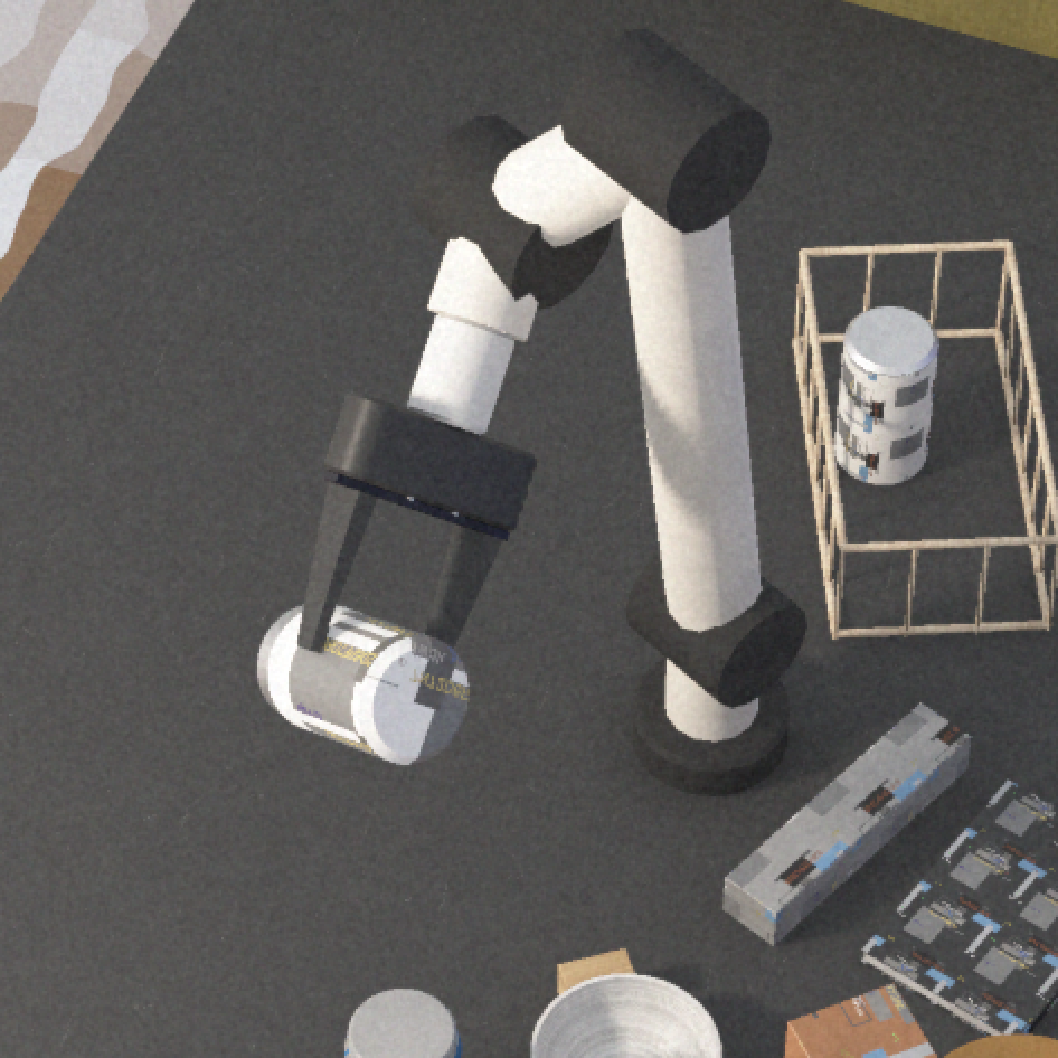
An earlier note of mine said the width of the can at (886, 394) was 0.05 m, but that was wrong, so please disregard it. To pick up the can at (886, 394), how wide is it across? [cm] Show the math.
Distance from the camera ≈ 314.0 cm
Edges: (839, 391), (930, 399)
Apparent size = √((930 − 839)² + (399 − 391)²) = 91 px
Focal length ≈ 4500 px
Physical size = distance from the camera × apparent size ÷ focal length = 314.0 × 91 ÷ 4500 = 6.3 cm
